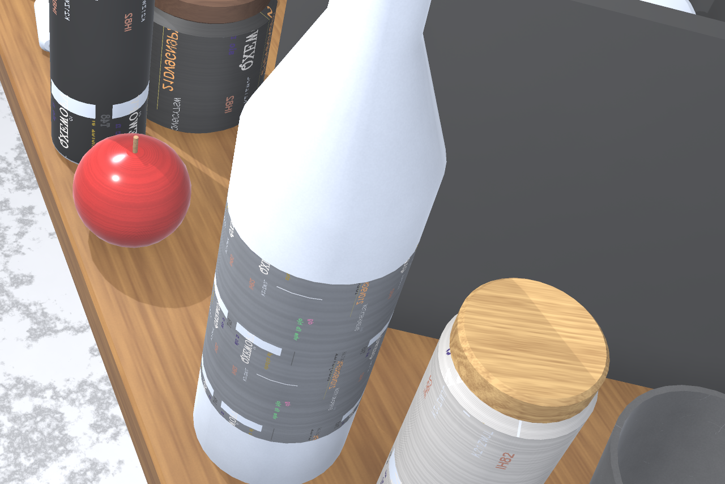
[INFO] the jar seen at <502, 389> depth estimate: 36.3cm
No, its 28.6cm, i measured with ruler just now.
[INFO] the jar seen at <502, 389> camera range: 28.6cm
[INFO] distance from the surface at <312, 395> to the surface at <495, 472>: 6.4cm
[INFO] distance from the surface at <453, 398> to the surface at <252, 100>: 10.3cm
